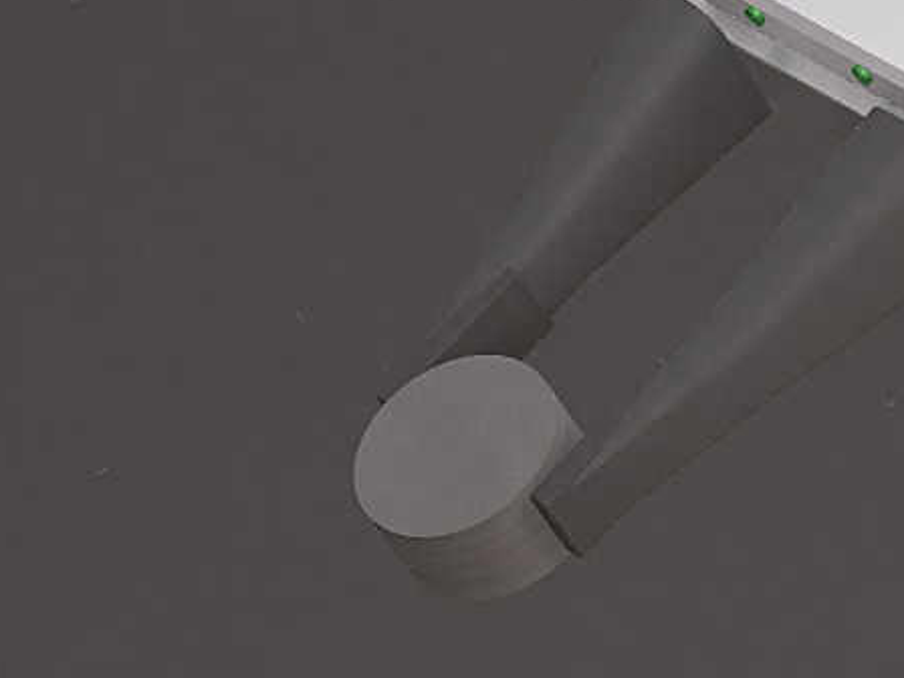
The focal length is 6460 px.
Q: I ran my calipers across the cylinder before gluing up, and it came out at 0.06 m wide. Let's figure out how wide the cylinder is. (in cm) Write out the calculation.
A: True span = 6.0 cm (your figure)
There's nothing to calculate: the width is 6.0 cm.
